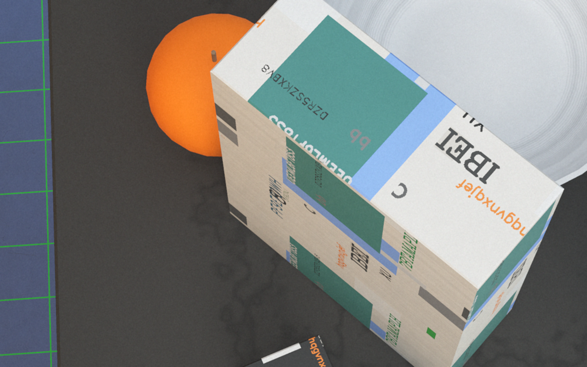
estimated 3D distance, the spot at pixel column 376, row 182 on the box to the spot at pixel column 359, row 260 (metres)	0.097
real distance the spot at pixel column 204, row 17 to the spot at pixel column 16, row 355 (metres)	0.986
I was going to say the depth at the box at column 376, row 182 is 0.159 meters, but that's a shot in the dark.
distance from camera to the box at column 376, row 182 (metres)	0.741
